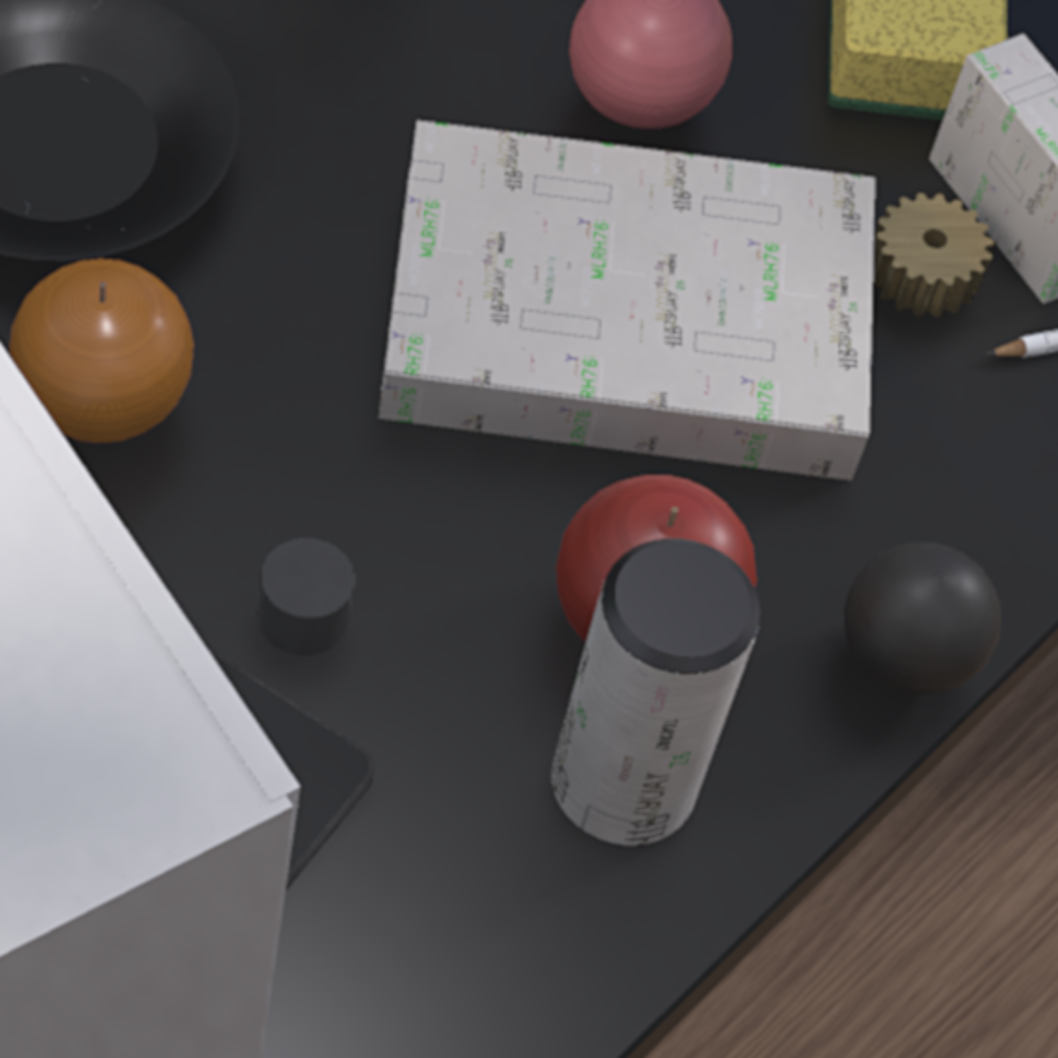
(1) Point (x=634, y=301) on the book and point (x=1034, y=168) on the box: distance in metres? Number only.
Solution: 0.17
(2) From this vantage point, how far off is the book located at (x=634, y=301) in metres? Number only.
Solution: 1.25
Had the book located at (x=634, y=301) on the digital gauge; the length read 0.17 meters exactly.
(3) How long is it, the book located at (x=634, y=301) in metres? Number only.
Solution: 0.17
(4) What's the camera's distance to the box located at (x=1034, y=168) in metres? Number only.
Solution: 1.15
